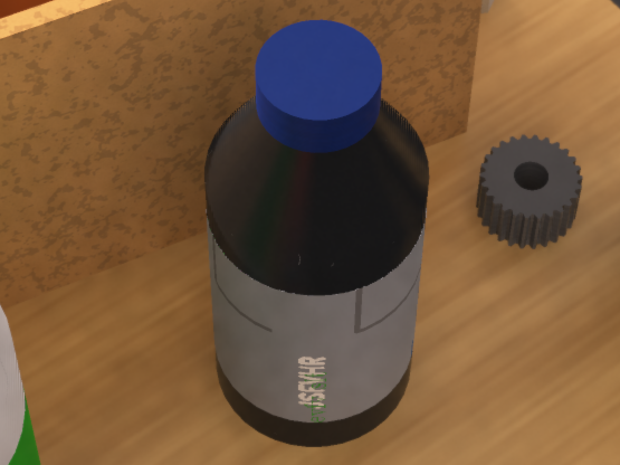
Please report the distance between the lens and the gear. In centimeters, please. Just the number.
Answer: 60.9
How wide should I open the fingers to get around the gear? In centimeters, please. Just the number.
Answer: 3
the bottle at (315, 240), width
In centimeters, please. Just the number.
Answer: 5.5
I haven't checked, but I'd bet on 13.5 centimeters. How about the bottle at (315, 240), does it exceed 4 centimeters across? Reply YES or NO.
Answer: YES
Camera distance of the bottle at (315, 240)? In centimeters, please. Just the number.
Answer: 49.6
